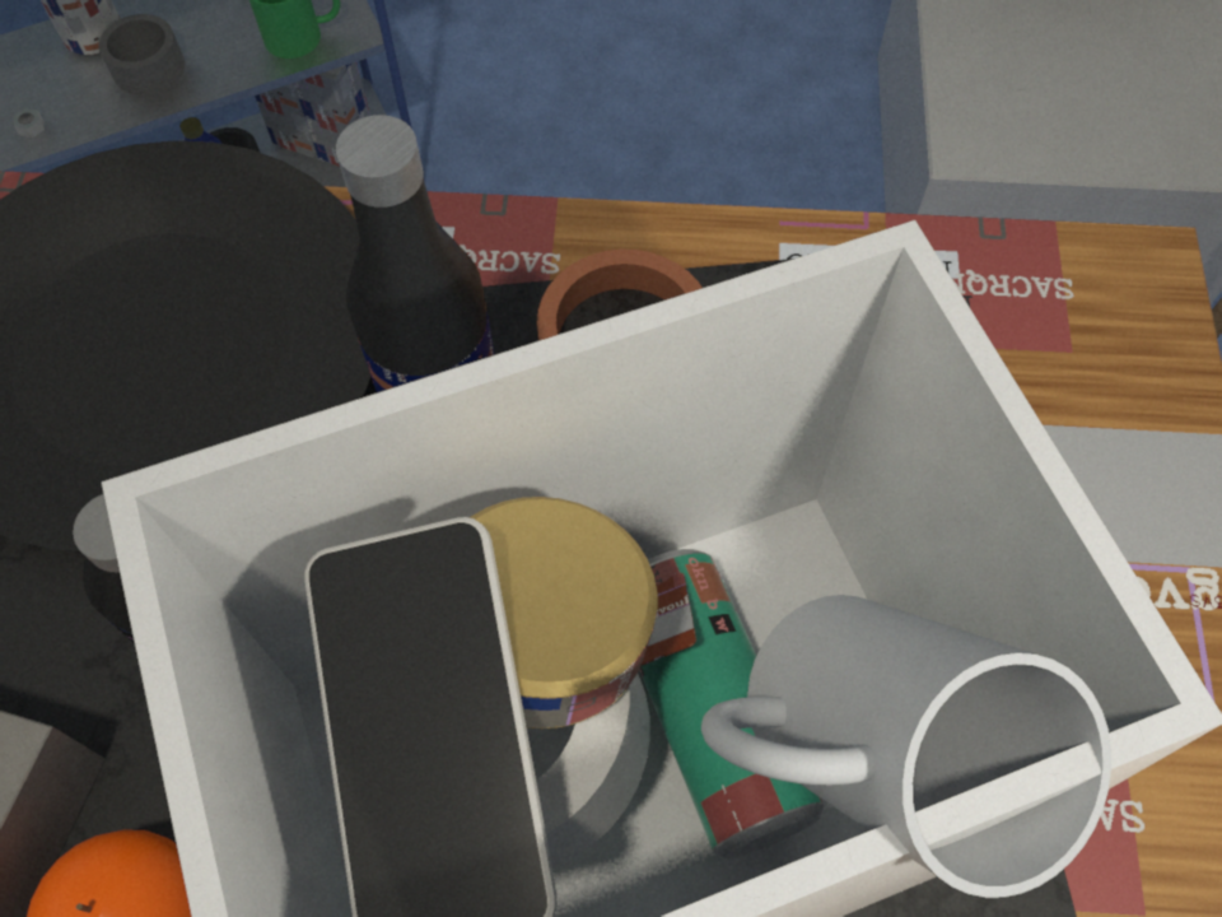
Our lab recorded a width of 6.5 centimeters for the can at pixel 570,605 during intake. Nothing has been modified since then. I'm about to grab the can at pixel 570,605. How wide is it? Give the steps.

Actual span = 6.5 cm, as given
So the width is 6.5 cm.
